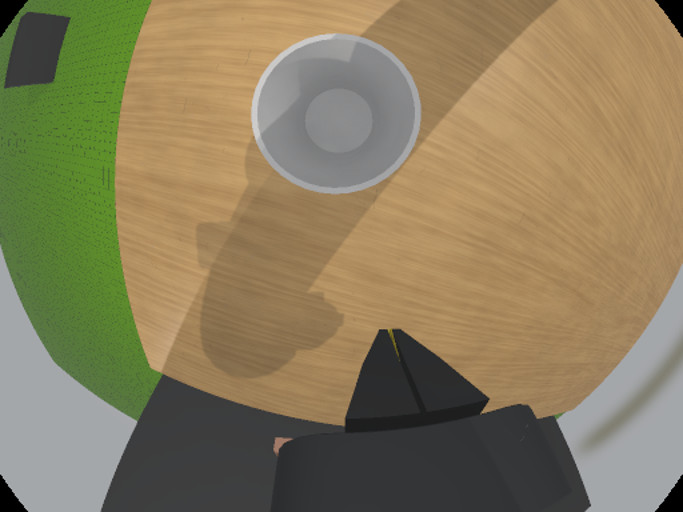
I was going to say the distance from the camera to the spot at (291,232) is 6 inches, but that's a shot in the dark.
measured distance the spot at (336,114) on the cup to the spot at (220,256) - 6 inches.
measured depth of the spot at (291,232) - 8 inches.
